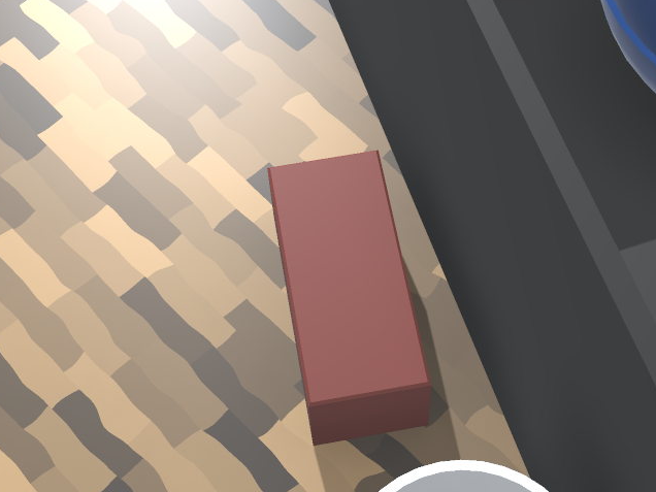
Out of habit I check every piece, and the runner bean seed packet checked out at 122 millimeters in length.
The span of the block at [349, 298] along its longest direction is 104 millimeters.
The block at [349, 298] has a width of 43 millimeters.
